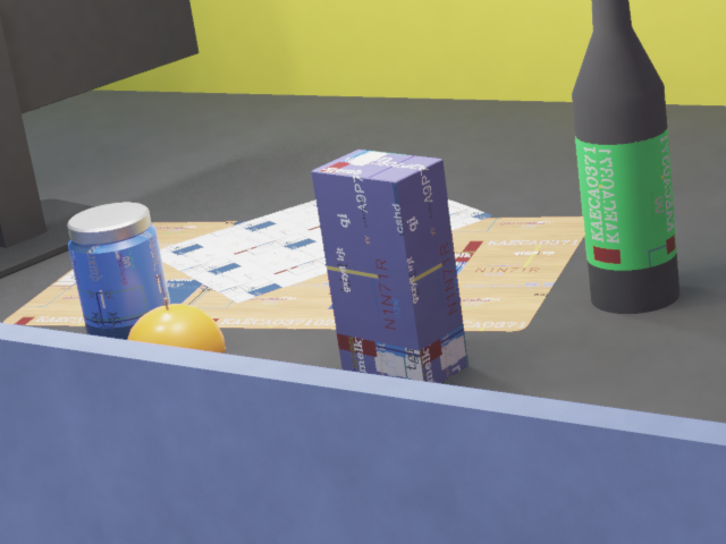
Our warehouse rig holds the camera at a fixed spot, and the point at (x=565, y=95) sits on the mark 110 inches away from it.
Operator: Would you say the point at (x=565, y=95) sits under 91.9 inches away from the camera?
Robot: No
